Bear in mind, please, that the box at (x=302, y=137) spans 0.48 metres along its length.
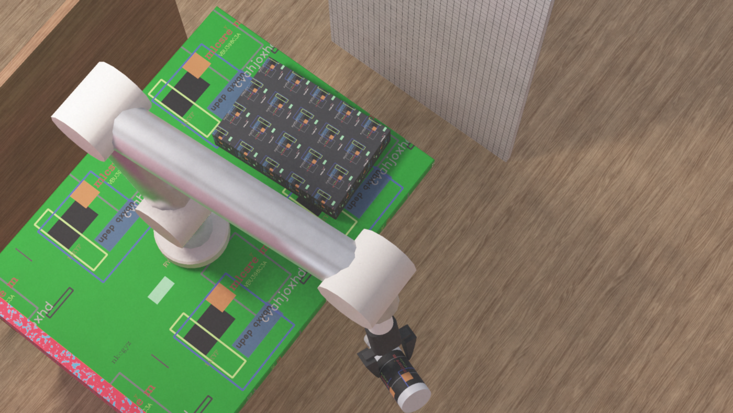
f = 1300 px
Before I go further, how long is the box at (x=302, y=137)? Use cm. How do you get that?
True size = 48.0 cm, as given
Answer: 48.0 cm
